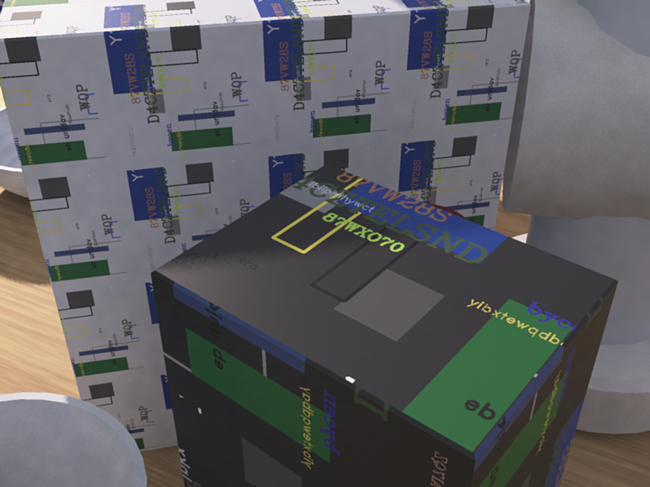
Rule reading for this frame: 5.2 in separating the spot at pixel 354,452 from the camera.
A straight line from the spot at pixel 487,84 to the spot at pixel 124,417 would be 6.3 in long.
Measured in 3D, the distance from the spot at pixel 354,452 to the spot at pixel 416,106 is 4.5 in.
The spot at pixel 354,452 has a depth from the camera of 5.2 in.
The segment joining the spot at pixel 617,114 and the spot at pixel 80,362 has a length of 7.1 in.
